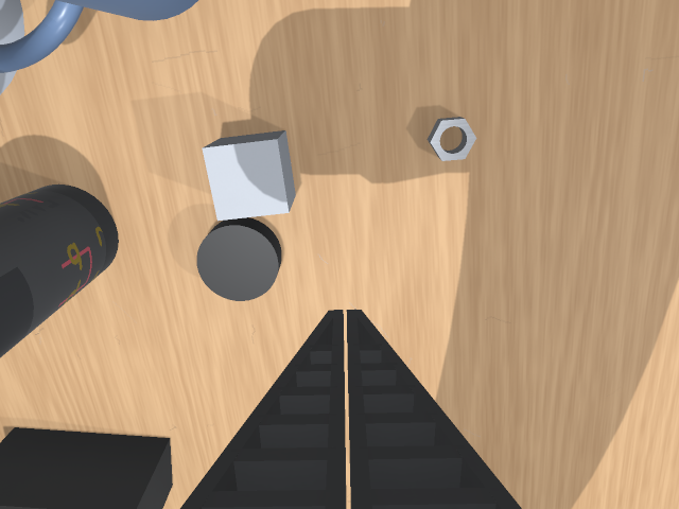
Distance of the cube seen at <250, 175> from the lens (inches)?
8.7
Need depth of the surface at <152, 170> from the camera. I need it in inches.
10
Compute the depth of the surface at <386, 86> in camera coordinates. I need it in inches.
9.4
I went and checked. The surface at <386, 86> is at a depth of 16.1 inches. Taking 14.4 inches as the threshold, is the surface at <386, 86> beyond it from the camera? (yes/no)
Yes
